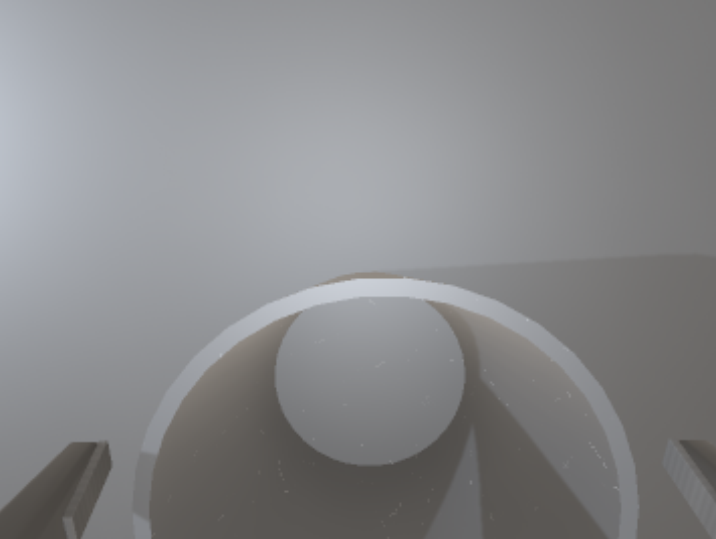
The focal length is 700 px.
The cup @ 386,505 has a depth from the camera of 19 cm.
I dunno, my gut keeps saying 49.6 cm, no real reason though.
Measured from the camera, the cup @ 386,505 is 19 cm away.
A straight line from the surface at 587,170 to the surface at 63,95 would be 14.7 cm long.
